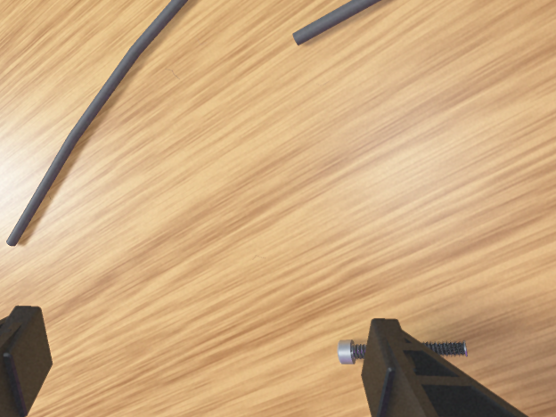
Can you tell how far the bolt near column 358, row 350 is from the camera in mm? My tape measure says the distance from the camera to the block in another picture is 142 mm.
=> 159 mm
